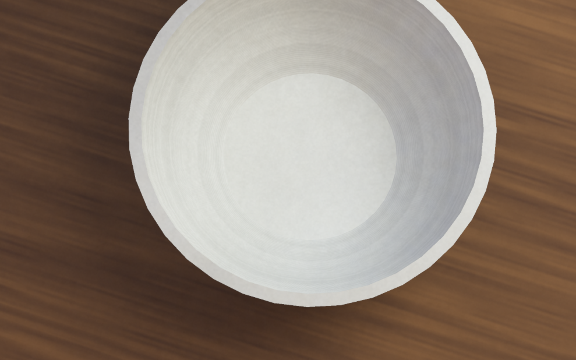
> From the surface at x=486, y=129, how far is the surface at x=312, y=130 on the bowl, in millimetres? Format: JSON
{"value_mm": 49}
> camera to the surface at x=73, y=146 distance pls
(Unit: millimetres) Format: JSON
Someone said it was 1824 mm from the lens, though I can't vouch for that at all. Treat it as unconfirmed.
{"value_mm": 342}
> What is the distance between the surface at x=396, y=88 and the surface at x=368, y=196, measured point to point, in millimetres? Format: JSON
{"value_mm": 28}
